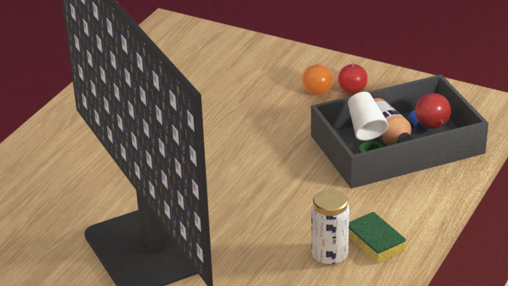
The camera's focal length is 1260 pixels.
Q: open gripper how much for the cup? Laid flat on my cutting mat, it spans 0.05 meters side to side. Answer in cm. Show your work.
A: Real size = 5.0 cm (as stated)
There's nothing to calculate: the width is 5.0 cm.
